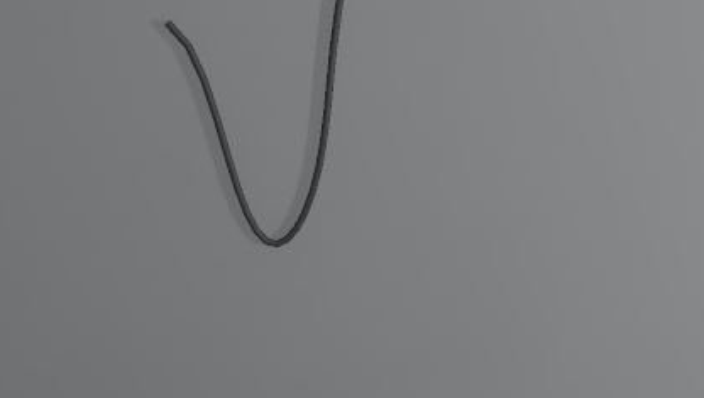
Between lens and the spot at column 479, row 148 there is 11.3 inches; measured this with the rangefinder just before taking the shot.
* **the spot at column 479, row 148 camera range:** 11.3 inches
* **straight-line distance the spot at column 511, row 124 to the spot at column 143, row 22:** 6 inches
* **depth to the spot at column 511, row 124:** 11.2 inches
